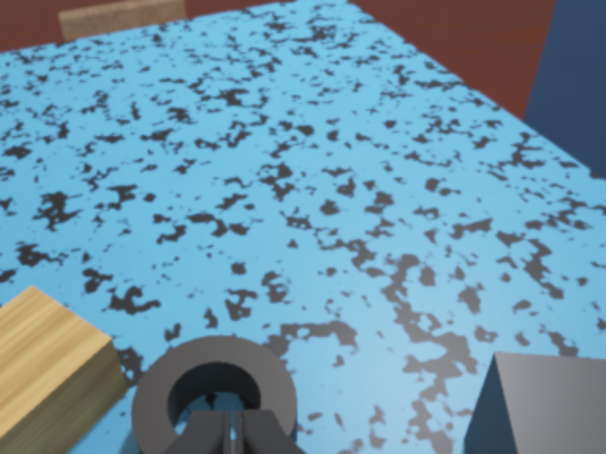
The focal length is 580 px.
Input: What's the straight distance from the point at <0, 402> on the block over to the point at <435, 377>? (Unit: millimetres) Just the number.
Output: 154
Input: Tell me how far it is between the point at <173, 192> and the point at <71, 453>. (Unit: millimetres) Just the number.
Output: 152
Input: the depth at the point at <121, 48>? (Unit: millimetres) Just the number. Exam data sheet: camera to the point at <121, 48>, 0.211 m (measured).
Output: 211
